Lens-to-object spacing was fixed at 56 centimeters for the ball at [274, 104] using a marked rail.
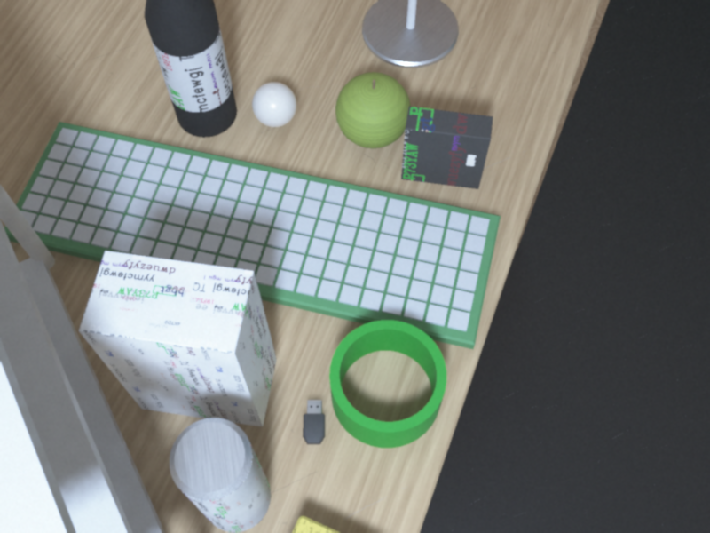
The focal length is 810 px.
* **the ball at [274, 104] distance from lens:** 56 centimeters
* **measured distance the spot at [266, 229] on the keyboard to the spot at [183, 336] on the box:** 17 centimeters
